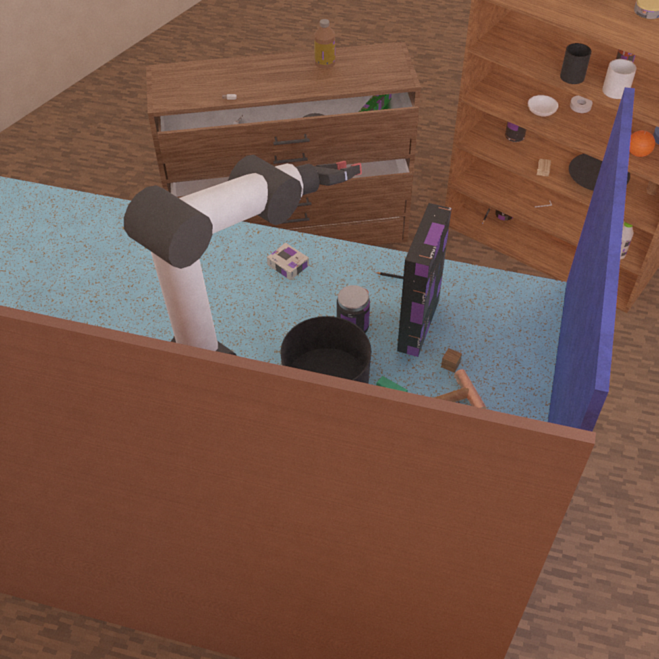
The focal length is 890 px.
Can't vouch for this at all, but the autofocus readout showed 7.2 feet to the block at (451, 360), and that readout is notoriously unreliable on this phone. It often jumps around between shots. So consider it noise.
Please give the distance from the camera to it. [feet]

6.7

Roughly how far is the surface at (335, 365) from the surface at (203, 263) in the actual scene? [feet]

1.5

